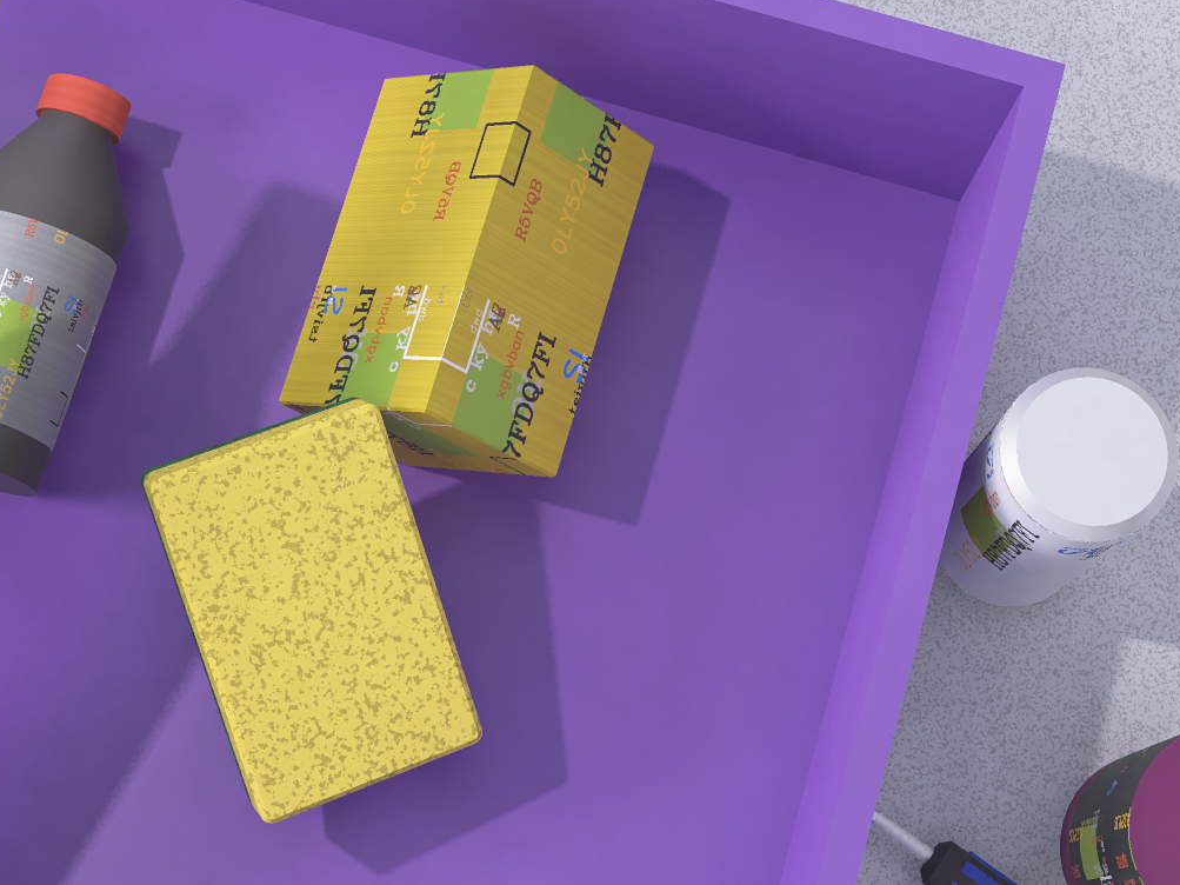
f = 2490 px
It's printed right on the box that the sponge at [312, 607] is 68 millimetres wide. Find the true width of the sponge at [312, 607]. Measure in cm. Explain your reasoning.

Real size = 6.8 cm (from the question)
Answer: 6.8 cm
